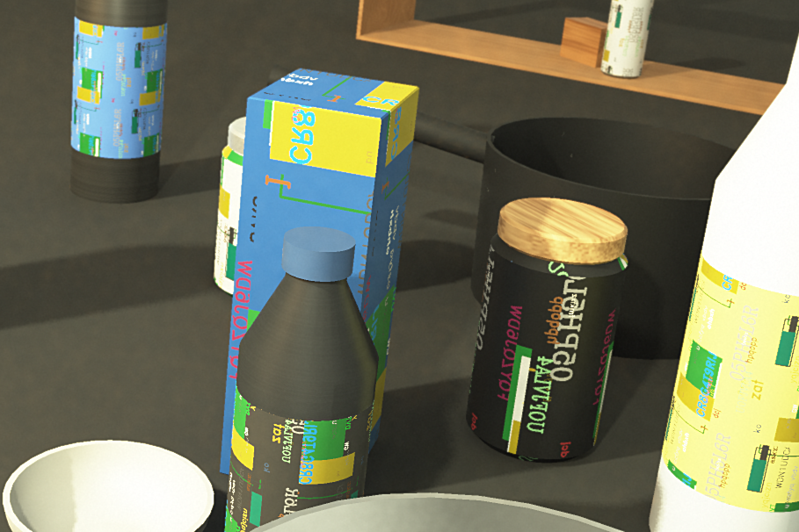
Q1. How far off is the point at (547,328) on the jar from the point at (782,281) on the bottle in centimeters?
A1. Around 14 cm

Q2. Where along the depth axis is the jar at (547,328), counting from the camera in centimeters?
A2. Around 67 cm

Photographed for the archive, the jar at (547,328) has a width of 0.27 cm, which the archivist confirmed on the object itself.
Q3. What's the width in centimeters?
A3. 0.27 cm can't be right. It looks like about 7.3 cm.

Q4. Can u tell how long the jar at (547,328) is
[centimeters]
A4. Around 14.6 cm

